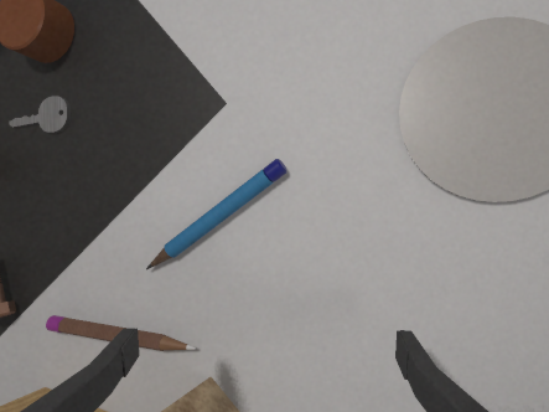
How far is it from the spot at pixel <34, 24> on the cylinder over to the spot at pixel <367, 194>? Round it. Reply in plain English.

About 23 cm apart.

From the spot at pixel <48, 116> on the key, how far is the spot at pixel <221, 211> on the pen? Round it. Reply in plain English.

15 cm or so.

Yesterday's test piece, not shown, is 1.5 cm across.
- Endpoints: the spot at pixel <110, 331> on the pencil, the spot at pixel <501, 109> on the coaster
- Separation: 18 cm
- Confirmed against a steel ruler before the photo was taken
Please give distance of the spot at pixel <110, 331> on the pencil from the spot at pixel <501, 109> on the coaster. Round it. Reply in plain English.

Straight line: 18 cm.

